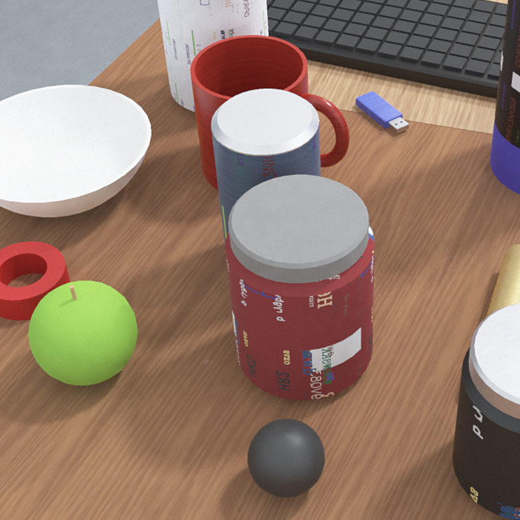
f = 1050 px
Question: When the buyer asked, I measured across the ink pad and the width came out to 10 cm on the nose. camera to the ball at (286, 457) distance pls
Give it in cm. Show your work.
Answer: Physical size ≈ 4.1 cm
Edges: (247, 458), (324, 458)
Size in pixels = 324 - 247 = 77 px
Distance from the camera = focal length × physical size / size in pixels = 1050 × 4.1 / 77 = 55.9 cm
